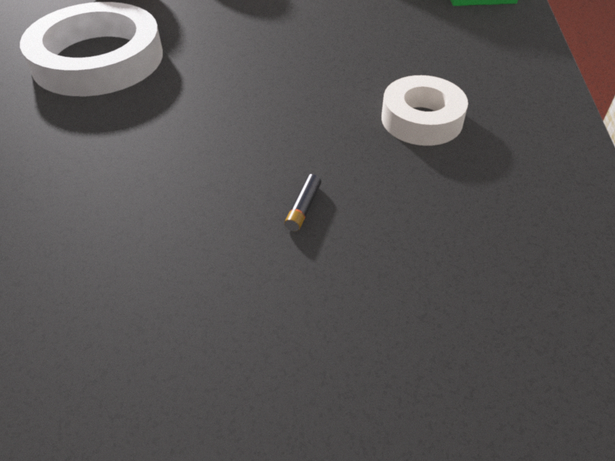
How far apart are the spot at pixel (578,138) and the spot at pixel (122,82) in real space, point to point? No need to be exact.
I get 0.36m.
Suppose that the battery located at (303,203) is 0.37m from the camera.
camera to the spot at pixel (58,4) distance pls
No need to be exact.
The depth is 0.58m.
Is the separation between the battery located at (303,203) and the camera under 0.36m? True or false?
False.
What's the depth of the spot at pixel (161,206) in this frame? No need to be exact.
The depth is 0.38m.
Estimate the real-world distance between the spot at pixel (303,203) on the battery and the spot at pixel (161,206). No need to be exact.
0.1m
